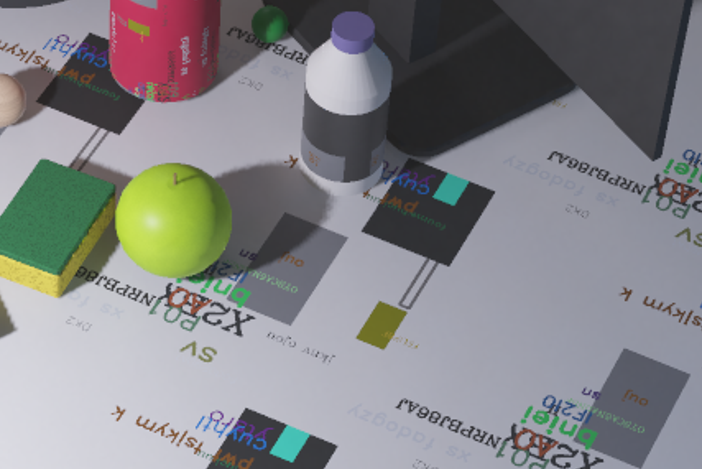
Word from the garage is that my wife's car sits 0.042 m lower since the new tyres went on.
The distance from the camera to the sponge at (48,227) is 2.21 m.
